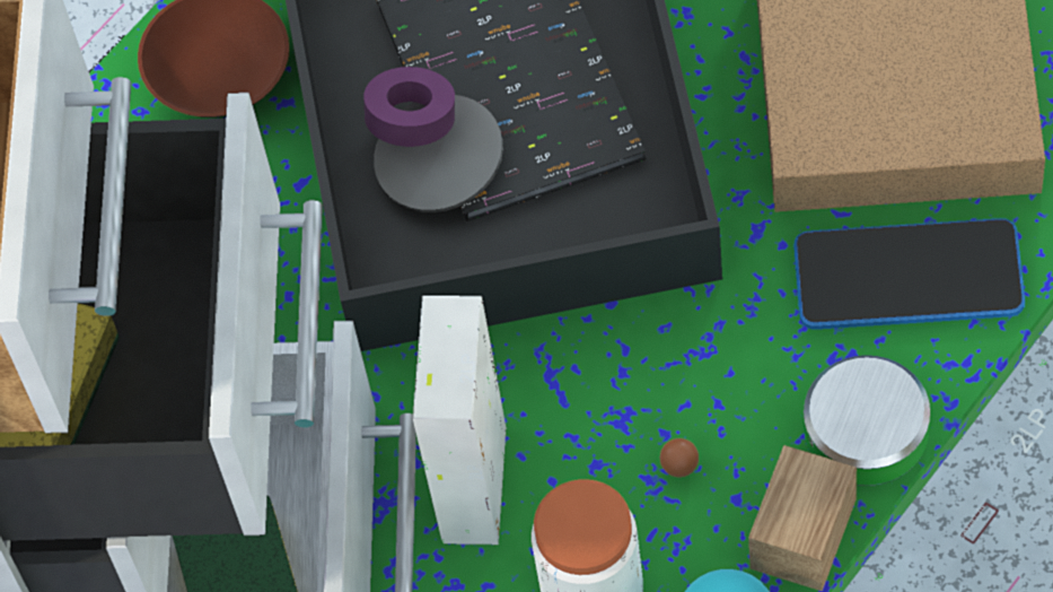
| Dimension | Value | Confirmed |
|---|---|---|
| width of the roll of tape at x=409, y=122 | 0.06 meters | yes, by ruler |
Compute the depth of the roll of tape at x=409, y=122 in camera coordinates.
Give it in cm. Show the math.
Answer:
Actual size ≈ 6.0 cm (given)
Edges: (365, 106), (454, 106)
Apparent size = 454 - 365 = 89 px
Focal length ≈ 3460 px
Depth = focal length * actual size / apparent size = 3460 * 6.0 / 89 = 233.3 cm
